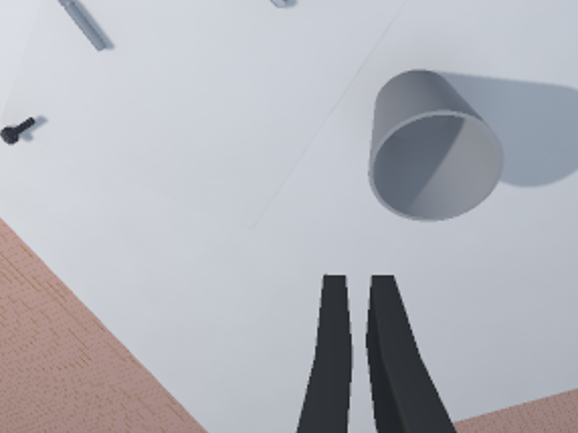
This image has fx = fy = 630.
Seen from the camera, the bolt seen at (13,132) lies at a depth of 483 millimeters.
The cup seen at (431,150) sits 478 millimeters from the camera.
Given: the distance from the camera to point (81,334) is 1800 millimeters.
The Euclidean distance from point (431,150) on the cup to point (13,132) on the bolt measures 316 millimeters.
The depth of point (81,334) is 1800 millimeters.
